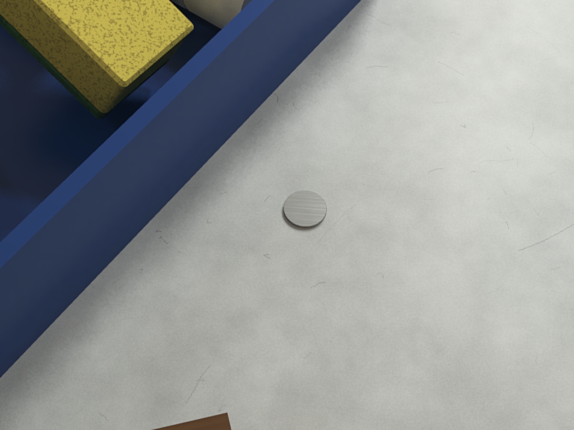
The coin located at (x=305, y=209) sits 20.9 inches from the camera.
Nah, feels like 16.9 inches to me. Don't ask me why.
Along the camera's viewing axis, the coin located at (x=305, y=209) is 20.9 inches out.
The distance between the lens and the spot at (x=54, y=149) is 21.5 inches.
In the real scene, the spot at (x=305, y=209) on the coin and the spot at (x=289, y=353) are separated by 3.3 inches, point to point.
